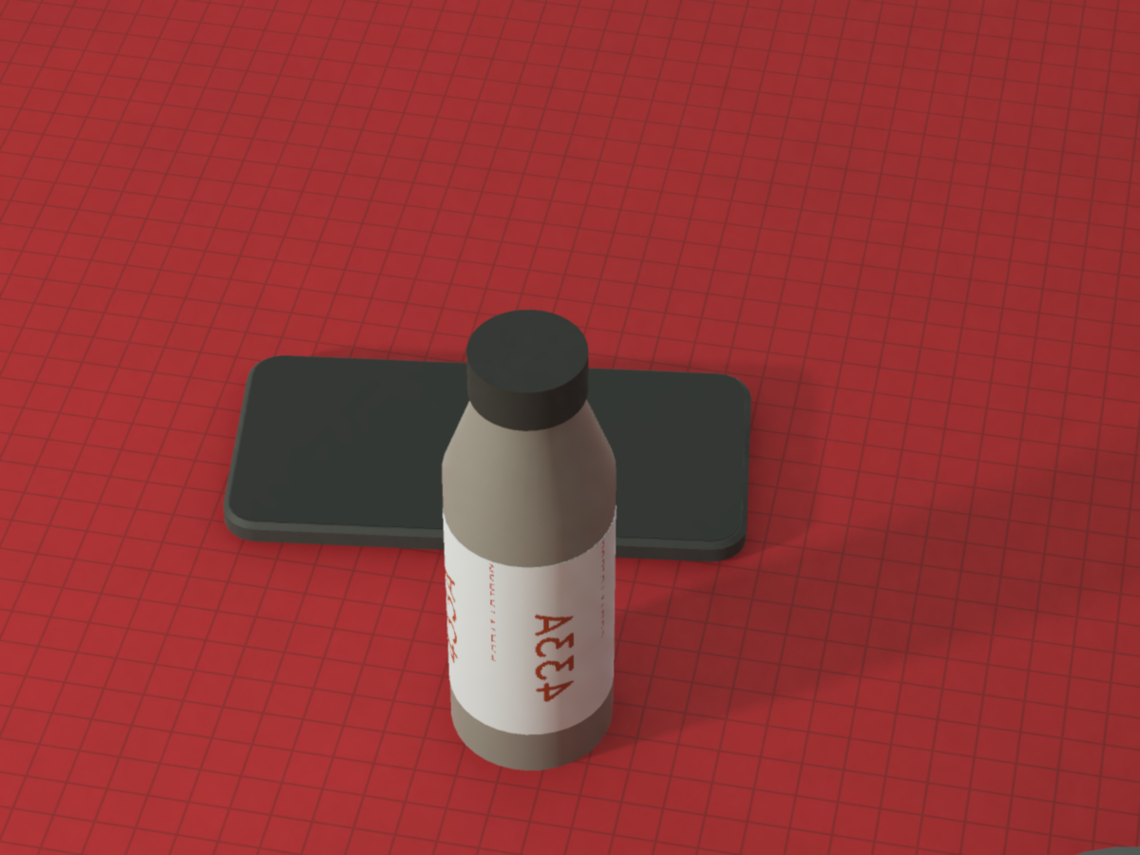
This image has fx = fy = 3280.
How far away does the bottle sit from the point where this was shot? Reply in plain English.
The camera is 823 millimetres from the bottle.

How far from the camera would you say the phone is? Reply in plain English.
Its depth is about 967 millimetres.

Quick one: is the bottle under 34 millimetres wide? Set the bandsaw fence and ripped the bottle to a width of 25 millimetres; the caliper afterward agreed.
yes

